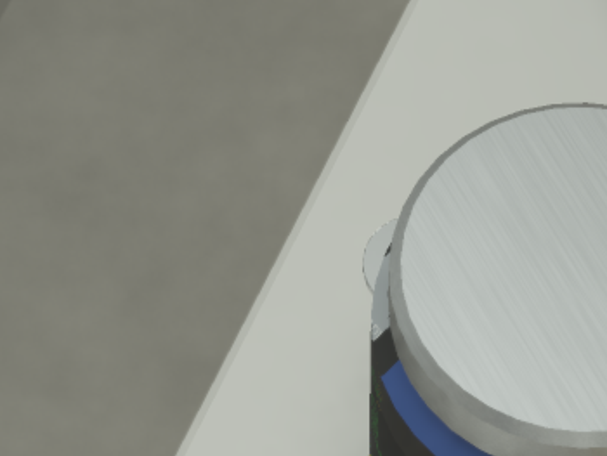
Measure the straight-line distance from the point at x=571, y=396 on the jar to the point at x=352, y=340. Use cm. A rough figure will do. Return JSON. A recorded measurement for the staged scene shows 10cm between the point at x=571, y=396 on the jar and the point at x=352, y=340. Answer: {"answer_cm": 10}
